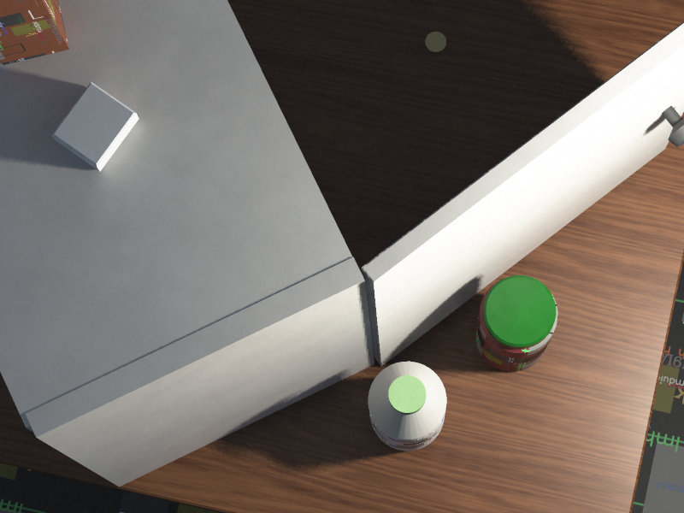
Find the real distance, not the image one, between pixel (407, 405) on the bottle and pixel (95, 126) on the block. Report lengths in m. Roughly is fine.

Between pixel (407, 405) on the bottle and pixel (95, 126) on the block, the distance is 0.4 m.

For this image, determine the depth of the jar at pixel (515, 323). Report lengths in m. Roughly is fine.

The jar at pixel (515, 323) sits 1.9 m from the camera.

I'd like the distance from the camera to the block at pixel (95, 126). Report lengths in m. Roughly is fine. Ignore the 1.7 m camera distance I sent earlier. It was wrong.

Relative to the camera, the block at pixel (95, 126) sits at a depth of 1.6 m.

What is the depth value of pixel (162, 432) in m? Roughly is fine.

Along the camera's viewing axis, pixel (162, 432) is 1.9 m out.

